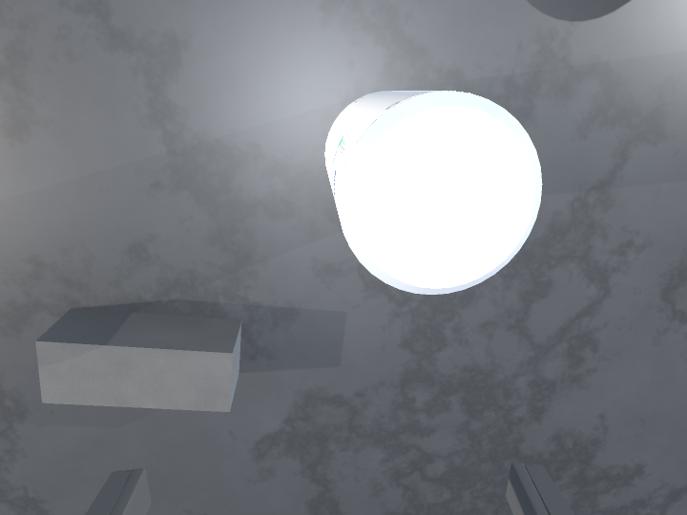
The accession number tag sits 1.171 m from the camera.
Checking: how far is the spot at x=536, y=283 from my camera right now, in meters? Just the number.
0.296
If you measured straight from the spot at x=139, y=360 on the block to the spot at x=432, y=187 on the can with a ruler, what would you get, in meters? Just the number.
0.188
